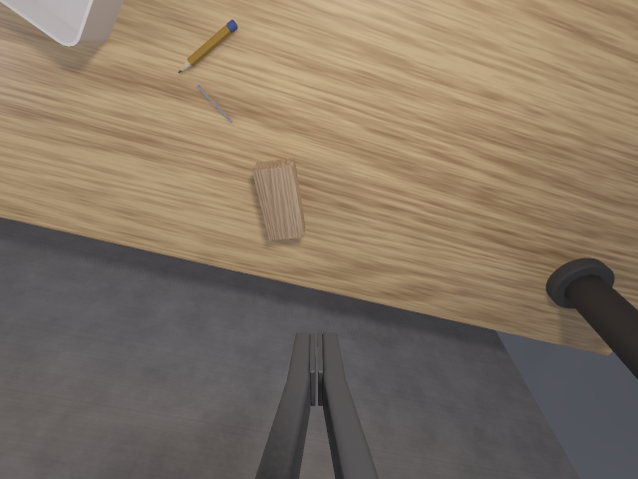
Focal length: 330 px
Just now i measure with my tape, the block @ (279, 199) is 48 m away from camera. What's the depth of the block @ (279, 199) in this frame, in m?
It looks closer to 0.424 m, so I'd double-check that 48 m.
